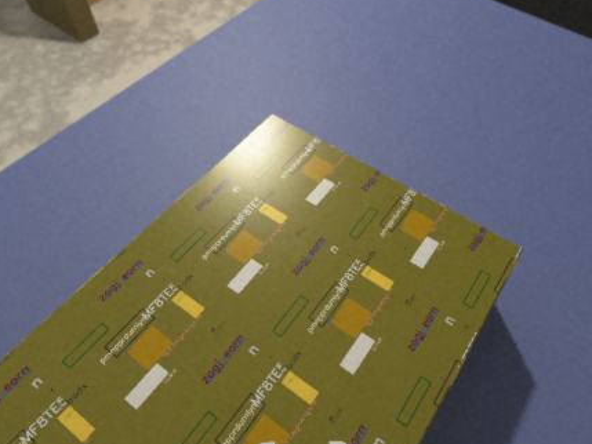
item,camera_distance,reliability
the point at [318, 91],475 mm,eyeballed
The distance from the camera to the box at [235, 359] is 173 mm.
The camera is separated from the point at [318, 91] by 320 mm.
